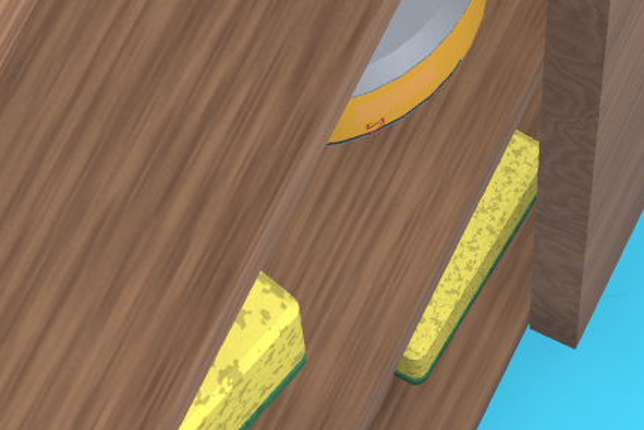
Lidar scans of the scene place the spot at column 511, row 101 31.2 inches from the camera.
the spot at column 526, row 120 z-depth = 39.2 inches.
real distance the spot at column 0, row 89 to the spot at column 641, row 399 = 16.6 inches.
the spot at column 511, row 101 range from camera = 31.2 inches.
